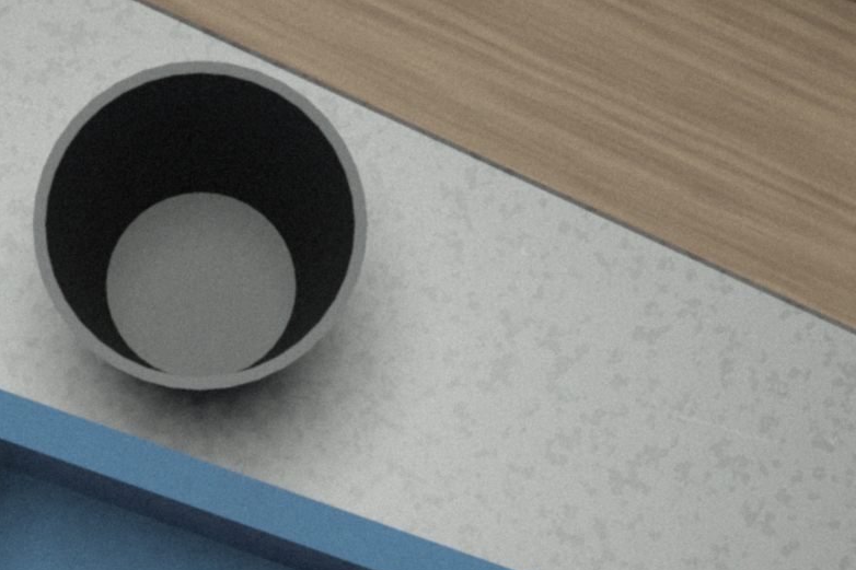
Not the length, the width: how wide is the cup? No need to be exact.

8 cm

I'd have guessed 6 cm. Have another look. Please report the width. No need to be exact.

8 cm

